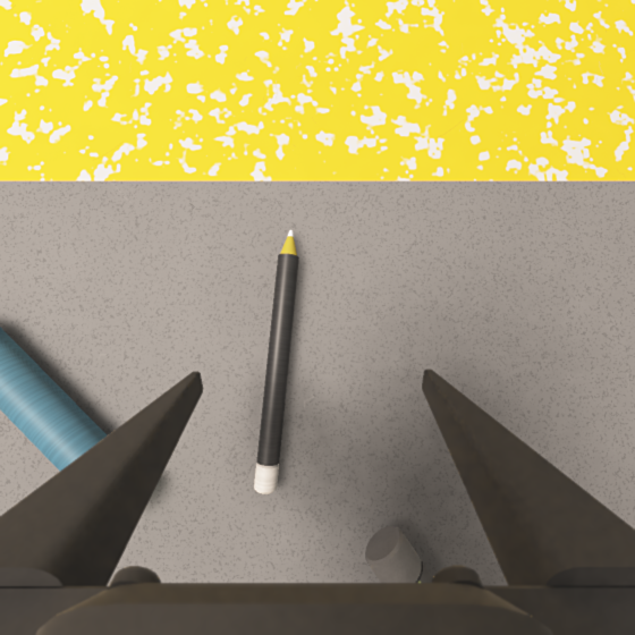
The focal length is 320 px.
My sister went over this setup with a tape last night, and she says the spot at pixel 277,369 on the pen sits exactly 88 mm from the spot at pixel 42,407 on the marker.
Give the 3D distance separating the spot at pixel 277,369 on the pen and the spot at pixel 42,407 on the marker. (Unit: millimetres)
88 mm.
